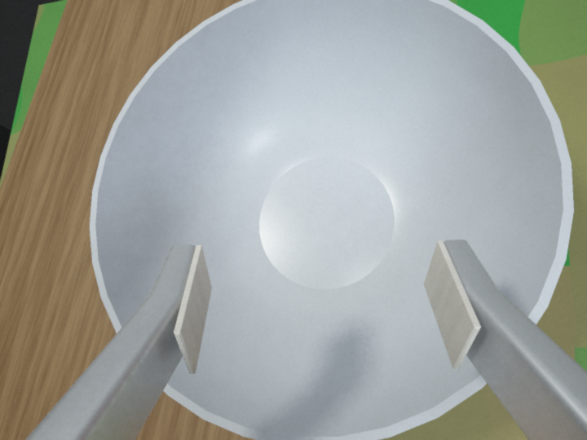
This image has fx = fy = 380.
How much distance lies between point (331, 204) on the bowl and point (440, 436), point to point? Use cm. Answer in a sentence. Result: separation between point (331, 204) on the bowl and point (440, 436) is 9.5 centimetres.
It's 9.5 centimetres, as stated.
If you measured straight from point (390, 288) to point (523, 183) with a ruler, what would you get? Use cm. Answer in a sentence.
I get 5.8 centimetres.
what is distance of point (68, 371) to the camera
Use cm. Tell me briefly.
17.6 centimetres from the camera.
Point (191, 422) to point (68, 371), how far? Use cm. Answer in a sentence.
I get 6.6 centimetres.
